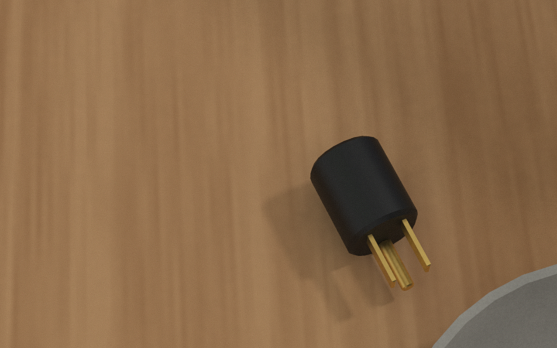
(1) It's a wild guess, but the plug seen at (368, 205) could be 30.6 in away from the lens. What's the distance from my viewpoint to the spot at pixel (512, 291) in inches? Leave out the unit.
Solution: 16.1
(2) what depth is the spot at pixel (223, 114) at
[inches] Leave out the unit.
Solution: 18.9
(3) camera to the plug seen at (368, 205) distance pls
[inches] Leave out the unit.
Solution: 17.1
